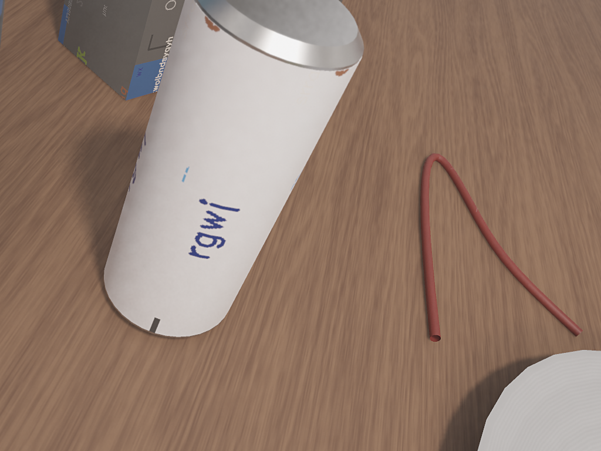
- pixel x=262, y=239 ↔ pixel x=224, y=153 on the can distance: 2 in.
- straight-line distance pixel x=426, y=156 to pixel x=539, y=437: 8 in.
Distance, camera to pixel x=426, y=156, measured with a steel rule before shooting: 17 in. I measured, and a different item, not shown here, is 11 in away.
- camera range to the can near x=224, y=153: 7 in.
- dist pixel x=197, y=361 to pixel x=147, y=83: 7 in.
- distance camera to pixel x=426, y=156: 17 in.
